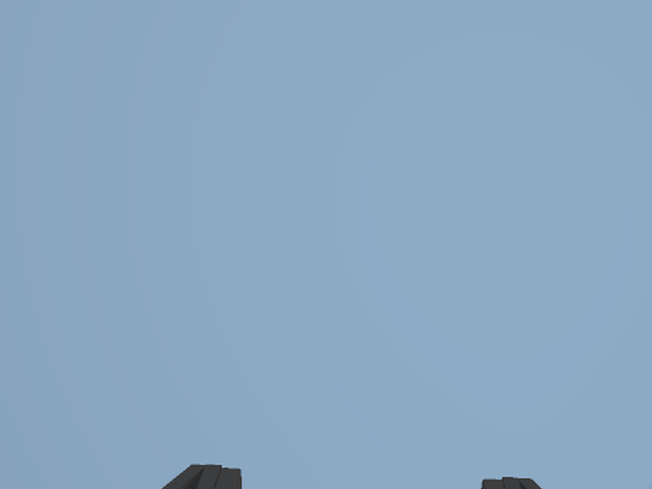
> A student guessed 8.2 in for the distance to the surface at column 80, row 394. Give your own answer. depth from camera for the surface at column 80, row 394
approx. 6.7 in
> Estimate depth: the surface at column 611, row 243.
approx. 5.6 in
